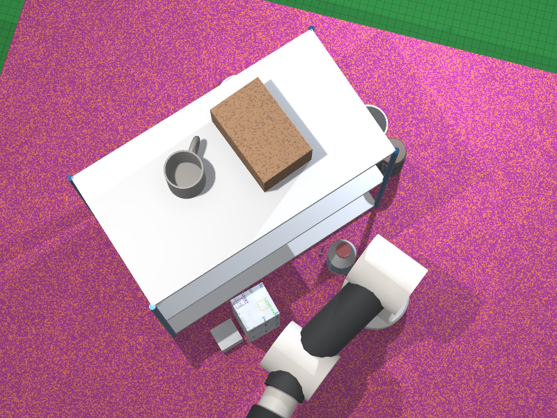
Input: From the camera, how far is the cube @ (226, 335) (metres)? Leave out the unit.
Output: 2.46
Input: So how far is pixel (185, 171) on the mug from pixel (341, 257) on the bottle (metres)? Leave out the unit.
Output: 0.44
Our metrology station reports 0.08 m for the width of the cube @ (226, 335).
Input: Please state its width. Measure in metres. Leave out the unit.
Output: 0.08
